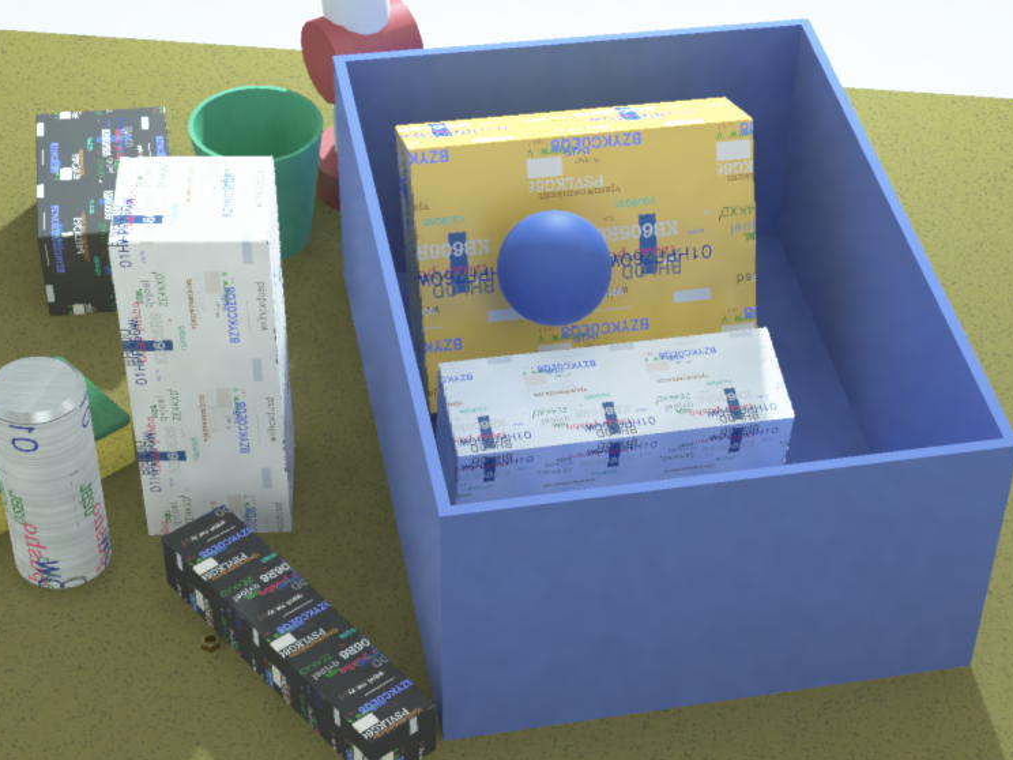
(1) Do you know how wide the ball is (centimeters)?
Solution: Width-wise, the ball comes in at 6 cm.
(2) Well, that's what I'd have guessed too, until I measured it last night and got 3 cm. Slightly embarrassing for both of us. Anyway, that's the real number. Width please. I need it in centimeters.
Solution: In reality, the ball is 3 cm wide.
